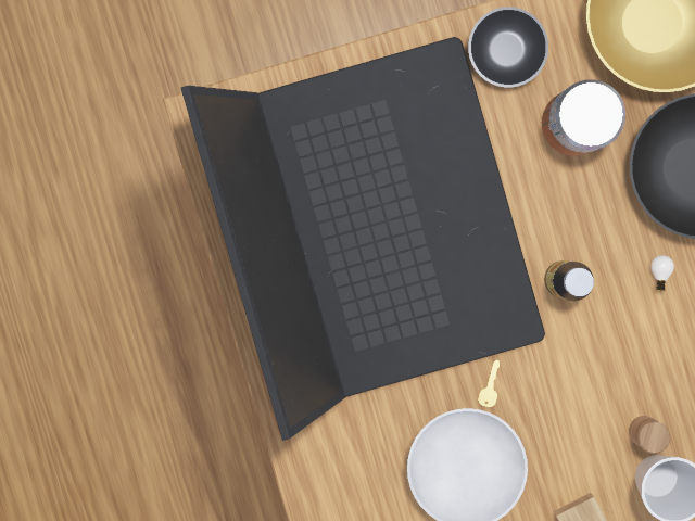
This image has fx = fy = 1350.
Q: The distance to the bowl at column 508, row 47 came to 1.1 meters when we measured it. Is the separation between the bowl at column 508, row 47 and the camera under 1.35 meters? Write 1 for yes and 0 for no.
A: 1
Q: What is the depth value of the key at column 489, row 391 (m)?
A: ~1.1 meters.
